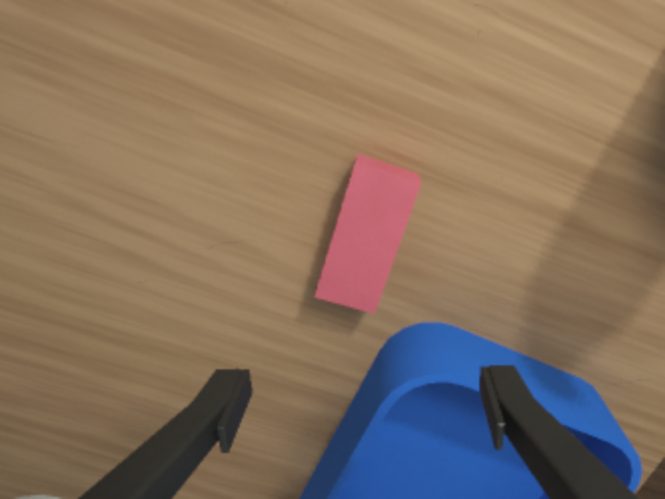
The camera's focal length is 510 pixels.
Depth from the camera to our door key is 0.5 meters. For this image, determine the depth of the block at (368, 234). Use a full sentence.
Seen from the camera, the block at (368, 234) lies at a depth of 0.279 meters.

